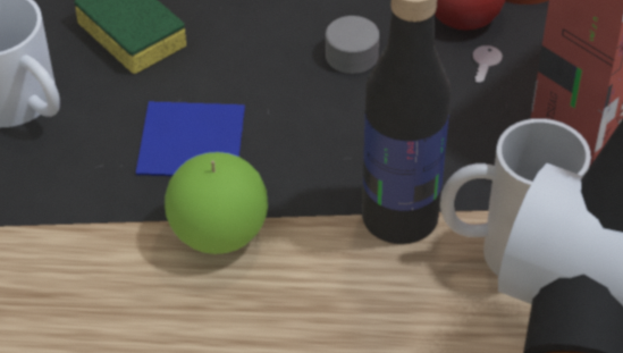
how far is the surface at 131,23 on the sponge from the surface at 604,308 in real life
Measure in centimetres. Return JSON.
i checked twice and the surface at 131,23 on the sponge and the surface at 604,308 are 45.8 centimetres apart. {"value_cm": 45.8}
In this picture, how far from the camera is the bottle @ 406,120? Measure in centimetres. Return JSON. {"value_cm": 81.1}
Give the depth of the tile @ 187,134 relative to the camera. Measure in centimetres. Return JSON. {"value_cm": 95.6}
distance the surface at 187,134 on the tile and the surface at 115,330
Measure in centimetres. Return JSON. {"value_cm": 16.3}
